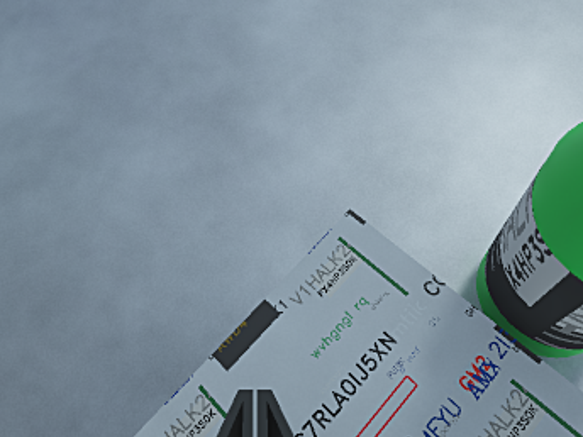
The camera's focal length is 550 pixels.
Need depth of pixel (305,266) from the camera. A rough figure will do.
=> Close to 7 inches.
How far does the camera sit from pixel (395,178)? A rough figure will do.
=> Somewhere near 9 inches.
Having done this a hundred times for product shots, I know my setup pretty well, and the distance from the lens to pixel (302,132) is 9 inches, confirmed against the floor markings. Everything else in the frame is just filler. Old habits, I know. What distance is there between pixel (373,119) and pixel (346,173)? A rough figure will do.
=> I get 1 inch.
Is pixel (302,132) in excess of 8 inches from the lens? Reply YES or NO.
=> YES
